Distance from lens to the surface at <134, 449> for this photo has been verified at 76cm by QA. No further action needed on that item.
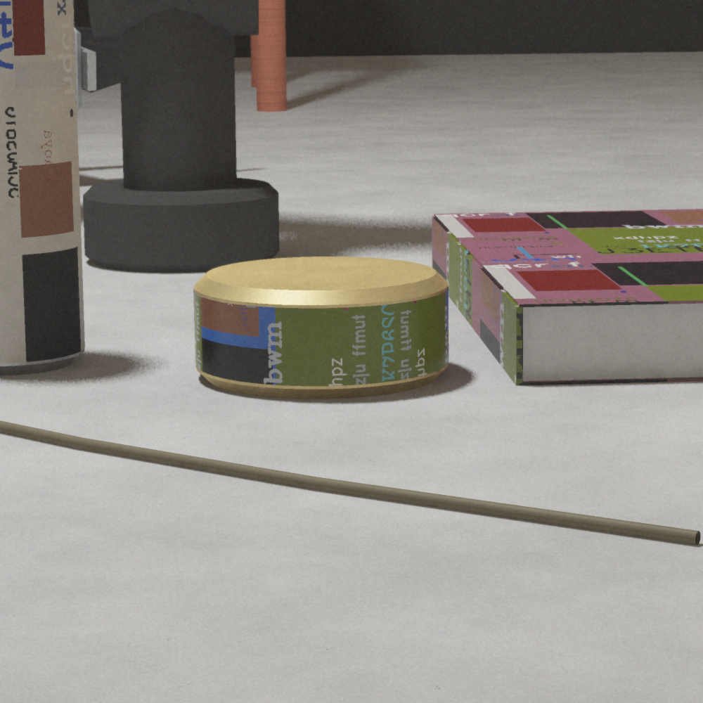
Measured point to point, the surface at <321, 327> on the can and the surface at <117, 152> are 118cm apart.
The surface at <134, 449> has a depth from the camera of 76cm.
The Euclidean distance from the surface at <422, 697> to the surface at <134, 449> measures 27cm.
